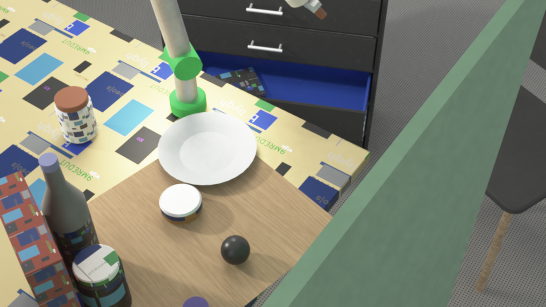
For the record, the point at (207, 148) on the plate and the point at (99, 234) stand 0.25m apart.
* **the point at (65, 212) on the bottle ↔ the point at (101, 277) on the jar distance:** 0.1m
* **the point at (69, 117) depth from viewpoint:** 1.28m
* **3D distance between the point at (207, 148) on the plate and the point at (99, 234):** 0.25m
